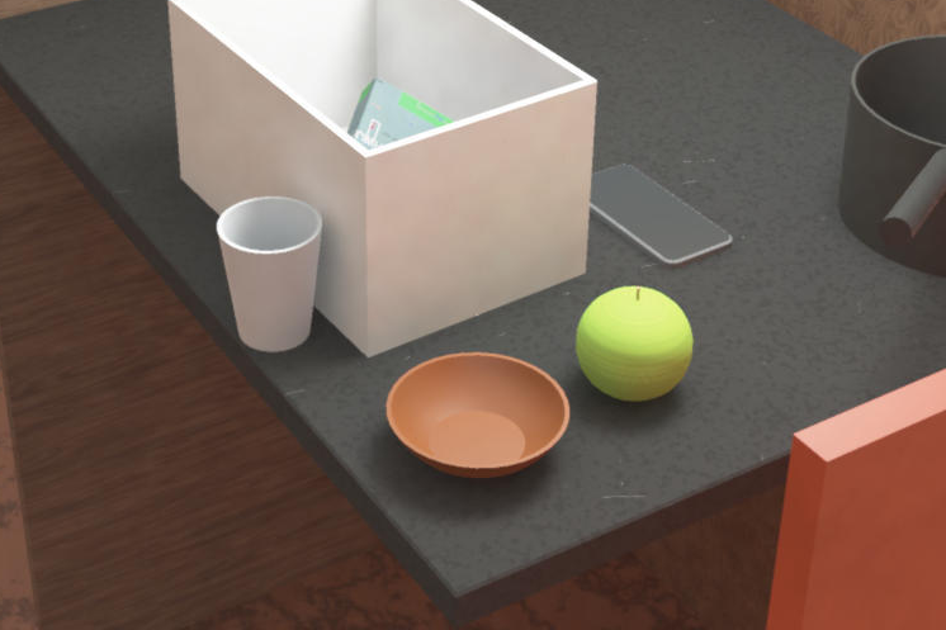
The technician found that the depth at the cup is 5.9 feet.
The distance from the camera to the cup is 5.9 feet.
